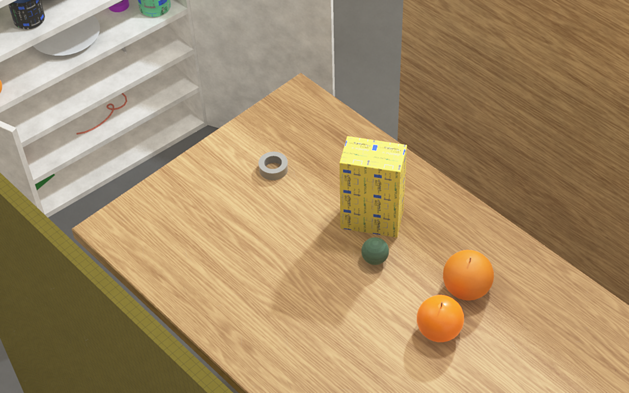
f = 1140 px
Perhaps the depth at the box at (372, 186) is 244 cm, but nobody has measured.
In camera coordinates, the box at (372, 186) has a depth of 186 cm.
